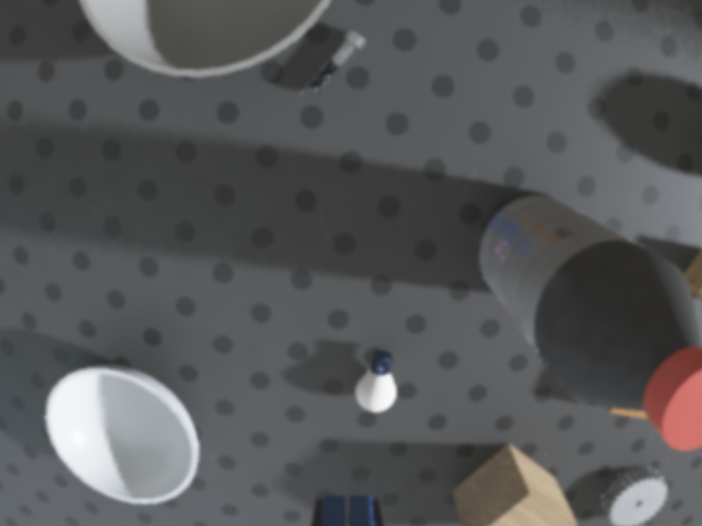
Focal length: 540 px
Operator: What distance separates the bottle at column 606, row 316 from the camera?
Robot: 16.9 cm
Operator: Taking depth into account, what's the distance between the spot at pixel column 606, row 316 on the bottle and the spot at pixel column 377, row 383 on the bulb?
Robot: 17.1 cm
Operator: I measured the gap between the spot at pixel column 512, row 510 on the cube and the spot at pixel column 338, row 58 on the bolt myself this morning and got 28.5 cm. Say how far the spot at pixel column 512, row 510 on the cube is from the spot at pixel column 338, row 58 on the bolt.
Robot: 28.5 cm
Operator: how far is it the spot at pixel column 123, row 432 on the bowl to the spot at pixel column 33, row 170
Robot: 18.7 cm
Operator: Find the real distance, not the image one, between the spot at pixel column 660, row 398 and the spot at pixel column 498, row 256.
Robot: 13.2 cm
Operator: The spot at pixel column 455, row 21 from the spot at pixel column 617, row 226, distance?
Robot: 15.7 cm
